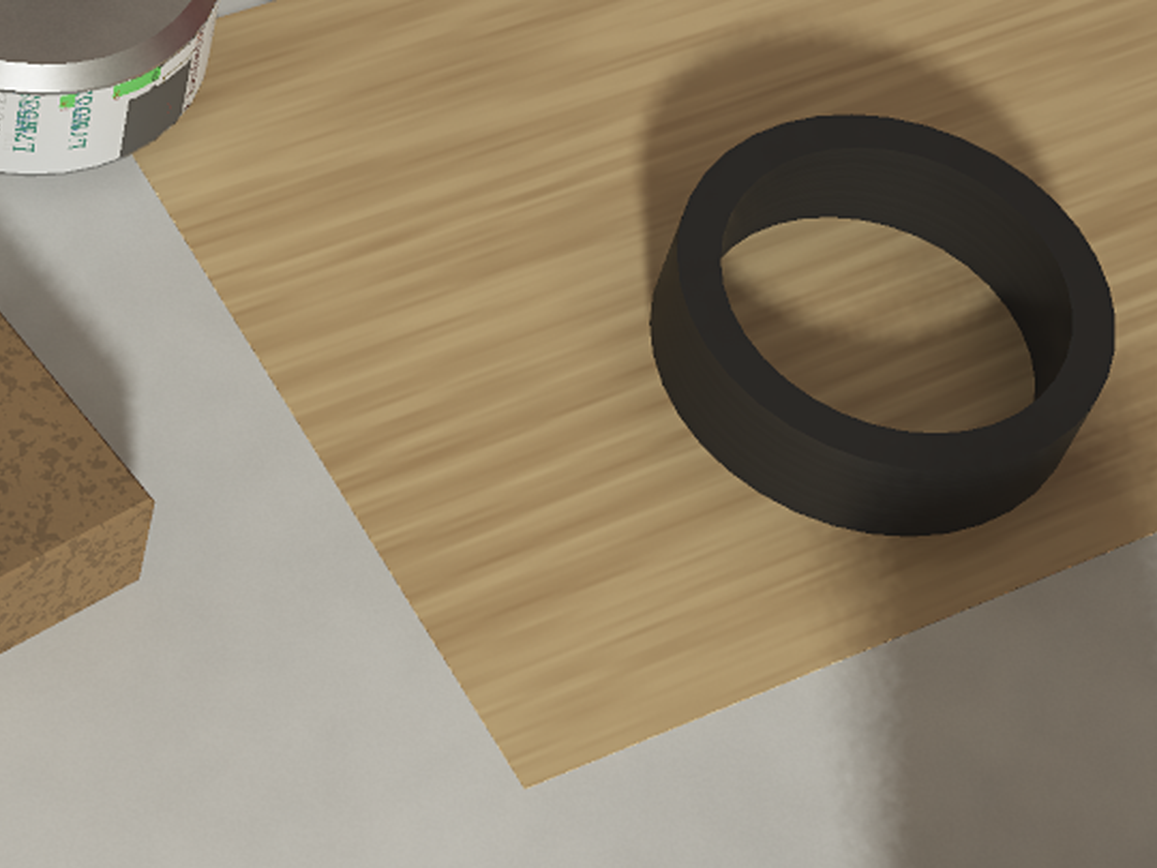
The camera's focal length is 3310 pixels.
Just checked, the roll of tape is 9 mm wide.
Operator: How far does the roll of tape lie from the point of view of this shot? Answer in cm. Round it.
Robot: 73 centimeters
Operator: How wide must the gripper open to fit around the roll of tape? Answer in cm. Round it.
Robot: About 9 centimeters, going by the photo. Is 9 mm a typo?
